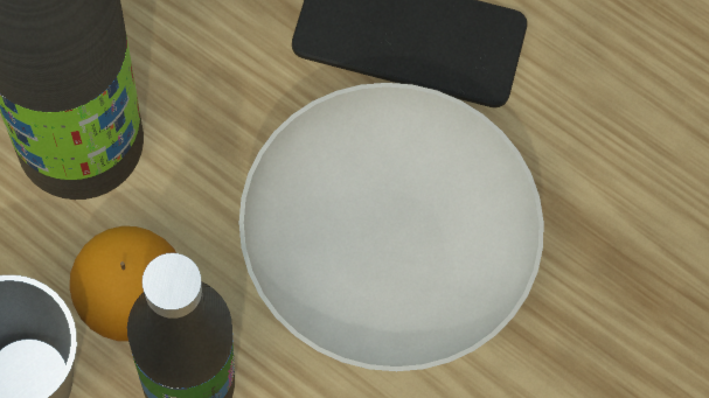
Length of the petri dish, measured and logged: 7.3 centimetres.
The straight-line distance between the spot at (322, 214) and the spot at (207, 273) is 8.7 centimetres.
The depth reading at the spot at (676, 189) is 109.7 centimetres.
